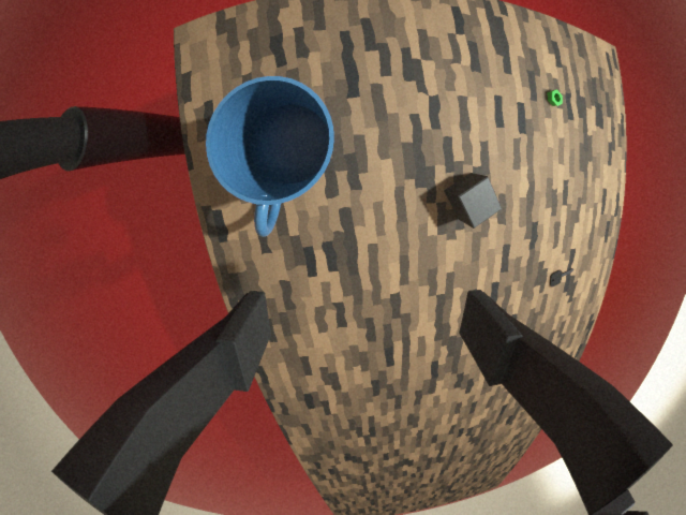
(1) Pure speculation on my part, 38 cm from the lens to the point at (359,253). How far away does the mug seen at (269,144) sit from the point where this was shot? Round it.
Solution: 26 cm
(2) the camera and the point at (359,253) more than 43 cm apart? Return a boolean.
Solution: False
